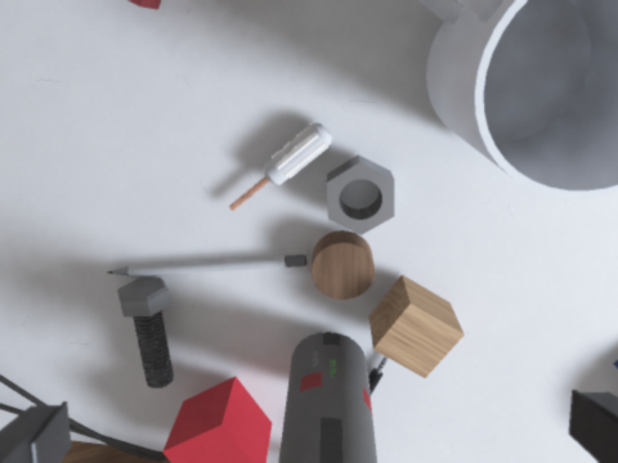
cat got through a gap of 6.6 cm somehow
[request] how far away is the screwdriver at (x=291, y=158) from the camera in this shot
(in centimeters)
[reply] 28.3 cm
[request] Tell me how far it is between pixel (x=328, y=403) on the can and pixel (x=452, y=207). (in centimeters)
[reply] 13.8 cm
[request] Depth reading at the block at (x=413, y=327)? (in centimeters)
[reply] 29.5 cm
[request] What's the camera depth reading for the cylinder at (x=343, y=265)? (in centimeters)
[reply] 30.2 cm
